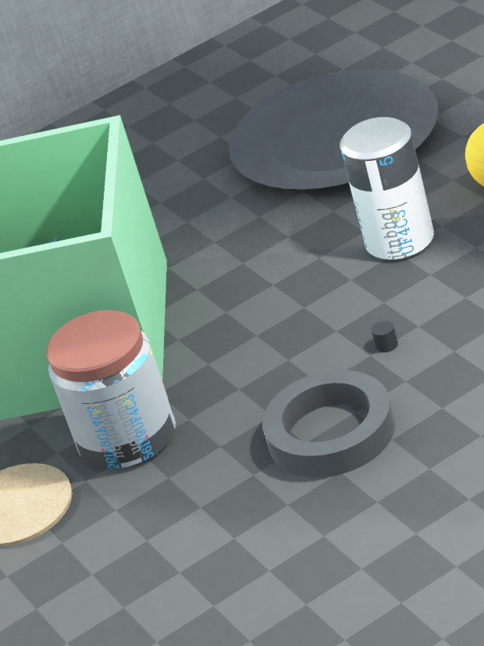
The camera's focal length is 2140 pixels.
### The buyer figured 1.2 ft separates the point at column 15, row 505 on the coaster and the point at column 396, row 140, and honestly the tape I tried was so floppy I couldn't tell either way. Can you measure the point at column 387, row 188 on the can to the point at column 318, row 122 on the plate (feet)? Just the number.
1

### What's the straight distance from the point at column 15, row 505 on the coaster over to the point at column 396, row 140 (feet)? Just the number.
1.6

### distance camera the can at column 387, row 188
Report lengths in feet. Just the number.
6.4

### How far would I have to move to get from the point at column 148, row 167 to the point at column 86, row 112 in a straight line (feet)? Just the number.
0.5

